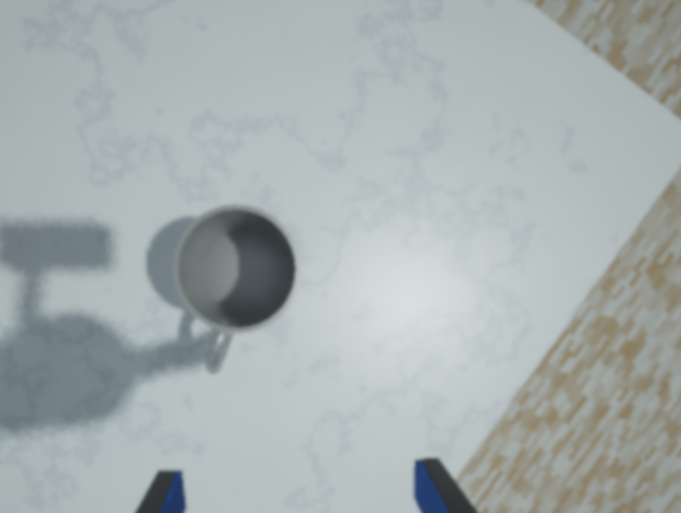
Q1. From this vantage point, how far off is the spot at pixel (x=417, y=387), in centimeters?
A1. The scene depth at the spot at pixel (x=417, y=387) is 39.4 centimeters.

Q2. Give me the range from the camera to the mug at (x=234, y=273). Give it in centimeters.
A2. The distance between the lens and the mug at (x=234, y=273) is 37.2 centimeters.

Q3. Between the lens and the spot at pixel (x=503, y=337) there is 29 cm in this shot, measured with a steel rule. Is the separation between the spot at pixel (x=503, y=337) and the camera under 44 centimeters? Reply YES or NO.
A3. YES

